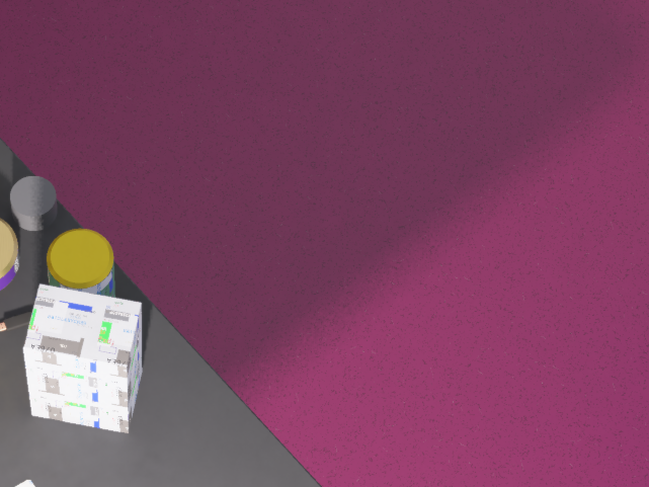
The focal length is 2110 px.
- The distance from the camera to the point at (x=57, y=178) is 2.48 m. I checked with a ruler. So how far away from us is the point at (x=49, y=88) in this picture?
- 2.53 m.
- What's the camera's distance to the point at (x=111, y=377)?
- 1.52 m.
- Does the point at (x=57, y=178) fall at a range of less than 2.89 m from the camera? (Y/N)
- Y.
